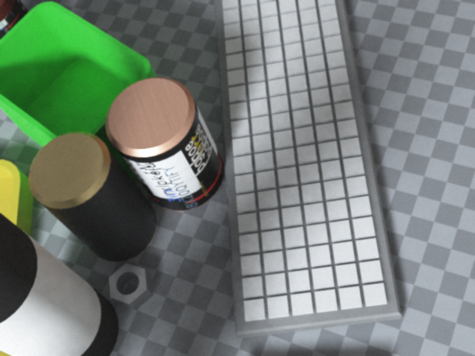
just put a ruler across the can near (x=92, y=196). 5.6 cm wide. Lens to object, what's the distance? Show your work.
True size ≈ 5.6 cm (your figure)
Endpoints: (65, 226), (123, 168)
Size in the image = √((123 - 65)² + (226 - 168)²) = 82 px
Focal length ≈ 690 px
Distance from the camera = focal length · true size / size in the image = 690 · 5.6 / 82 = 47.1 cm
